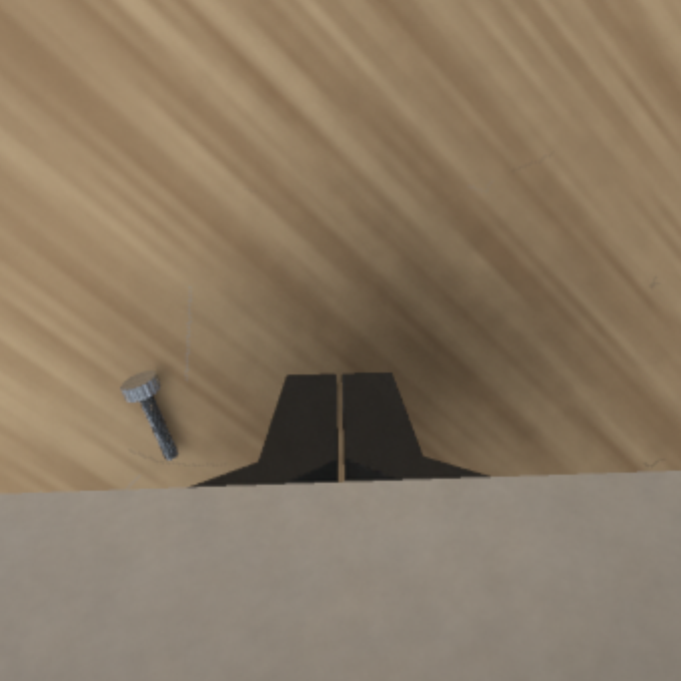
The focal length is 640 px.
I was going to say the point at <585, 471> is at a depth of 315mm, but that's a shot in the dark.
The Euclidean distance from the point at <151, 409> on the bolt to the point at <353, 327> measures 44mm.
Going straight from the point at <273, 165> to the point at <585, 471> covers 109mm.
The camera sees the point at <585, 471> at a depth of 163mm.
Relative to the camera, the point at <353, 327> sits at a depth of 137mm.
